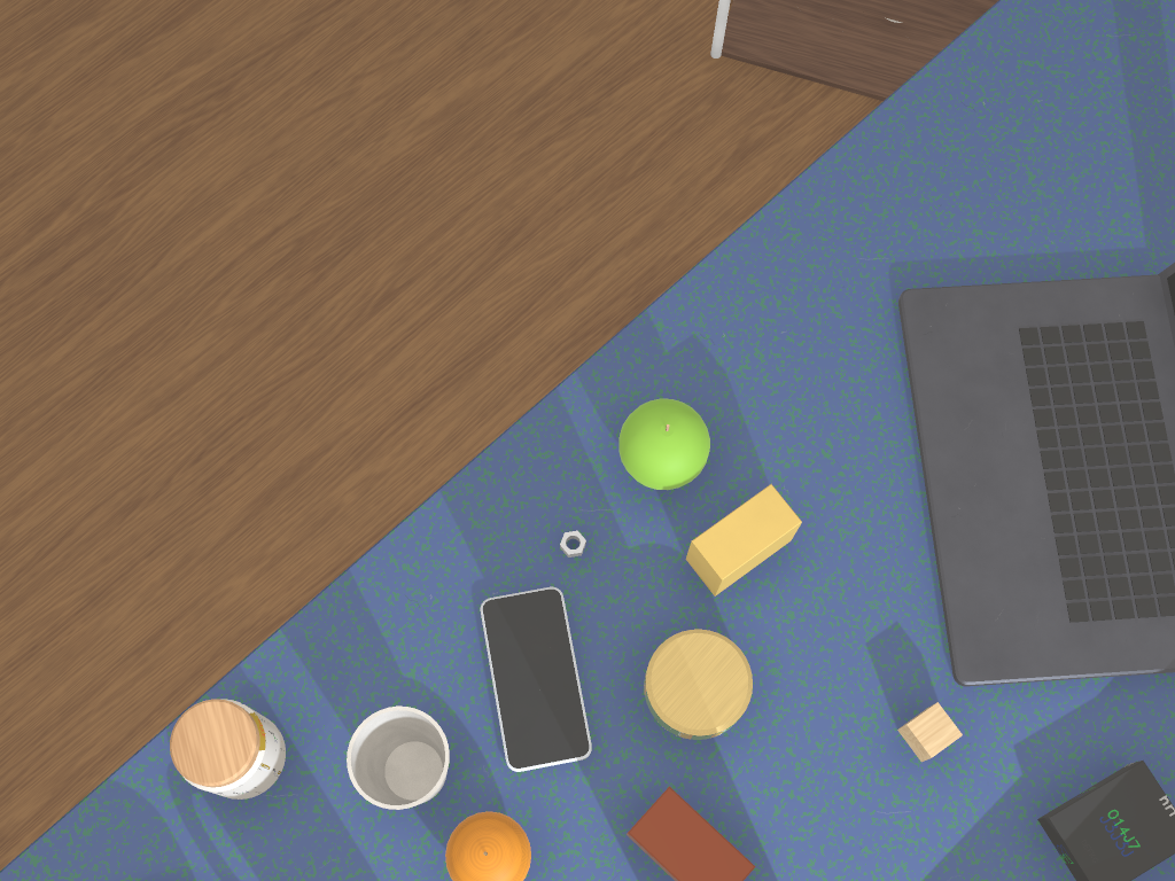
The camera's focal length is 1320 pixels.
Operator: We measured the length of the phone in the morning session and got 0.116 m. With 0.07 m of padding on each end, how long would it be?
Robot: 0.256 m
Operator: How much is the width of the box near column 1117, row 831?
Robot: Roughly 0.078 m
